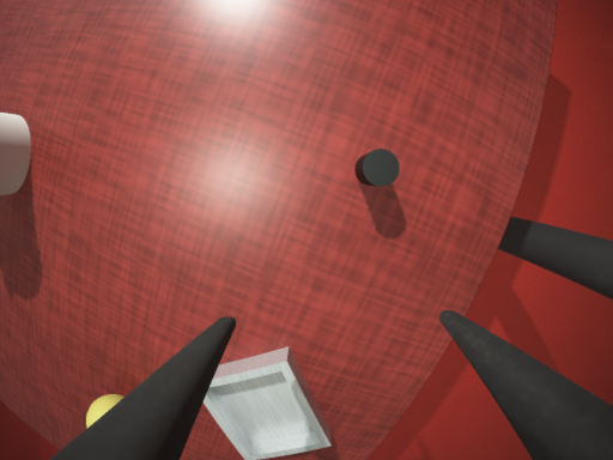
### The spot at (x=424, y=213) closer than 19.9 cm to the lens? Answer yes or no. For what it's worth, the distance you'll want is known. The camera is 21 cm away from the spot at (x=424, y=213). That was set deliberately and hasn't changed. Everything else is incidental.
No

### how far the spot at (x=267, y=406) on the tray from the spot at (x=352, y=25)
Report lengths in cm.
31.7 cm

